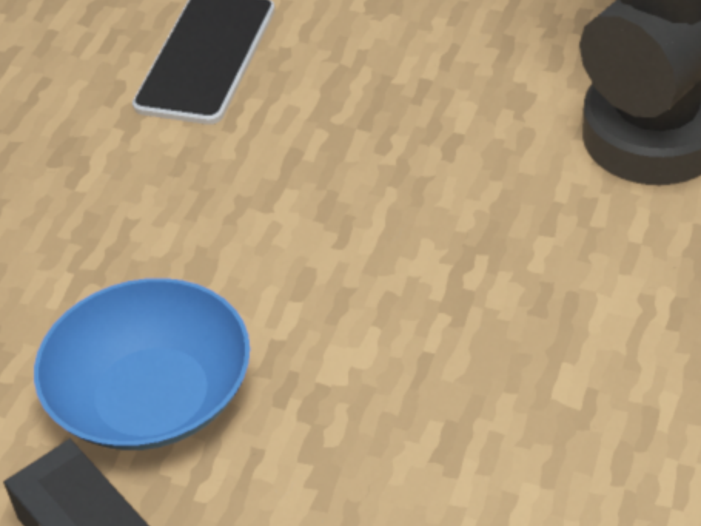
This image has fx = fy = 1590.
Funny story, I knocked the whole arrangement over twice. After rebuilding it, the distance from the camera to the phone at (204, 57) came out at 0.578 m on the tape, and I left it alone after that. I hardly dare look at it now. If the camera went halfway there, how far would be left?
0.289 m.
